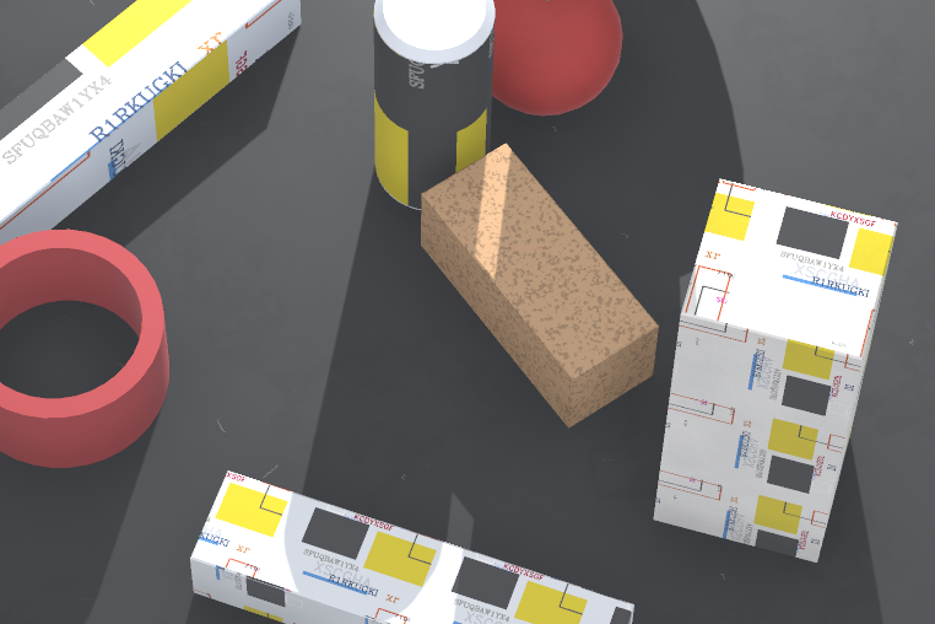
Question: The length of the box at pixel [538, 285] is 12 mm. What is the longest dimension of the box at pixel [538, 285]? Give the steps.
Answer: 12 mm can't be right, so I'll go by the picture.
Depth ≈ 168.1 cm
Edge pixels: (451, 176), (625, 391)
Span in the image = √((625 − 451)² + (391 − 176)²) = 277 px
Focal length ≈ 3750 px
True span = depth × span in the image / focal length = 168.1 × 277 / 3750 = 12.4 cm
